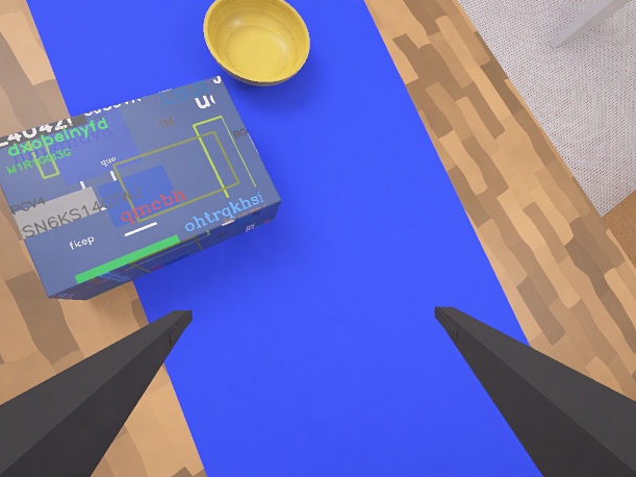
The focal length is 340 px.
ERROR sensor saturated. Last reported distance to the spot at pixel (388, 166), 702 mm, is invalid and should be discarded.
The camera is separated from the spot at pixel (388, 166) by 321 mm.
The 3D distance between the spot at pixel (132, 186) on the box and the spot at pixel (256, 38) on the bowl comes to 188 mm.
